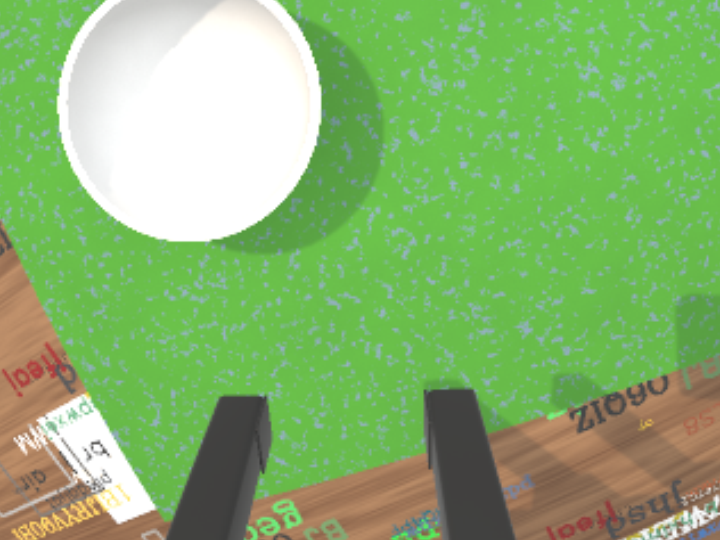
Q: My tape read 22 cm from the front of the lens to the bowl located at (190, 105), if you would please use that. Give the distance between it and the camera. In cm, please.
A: 22 cm.
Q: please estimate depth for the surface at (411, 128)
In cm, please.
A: Roughly 22.3 cm.
